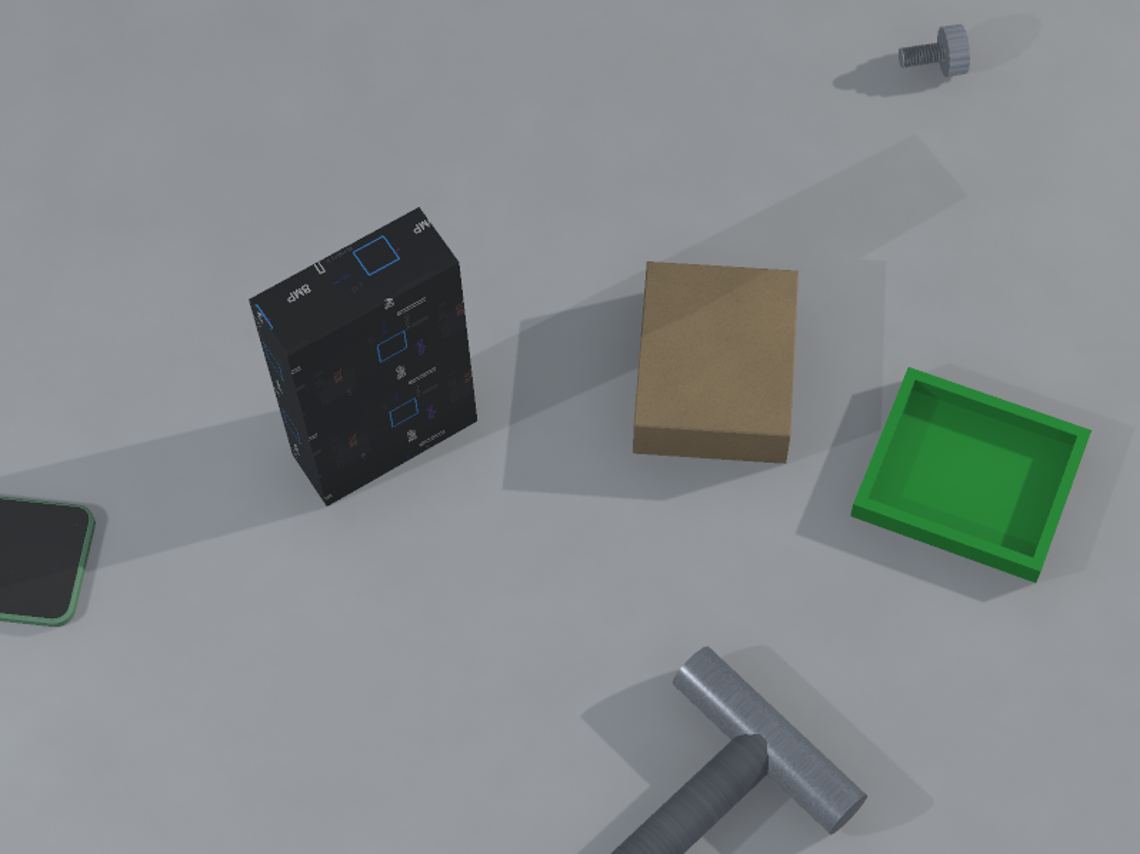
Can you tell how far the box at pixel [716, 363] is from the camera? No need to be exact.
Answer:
122 cm
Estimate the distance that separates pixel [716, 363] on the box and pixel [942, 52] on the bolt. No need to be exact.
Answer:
25 cm
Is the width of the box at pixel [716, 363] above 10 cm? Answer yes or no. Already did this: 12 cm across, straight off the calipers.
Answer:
yes
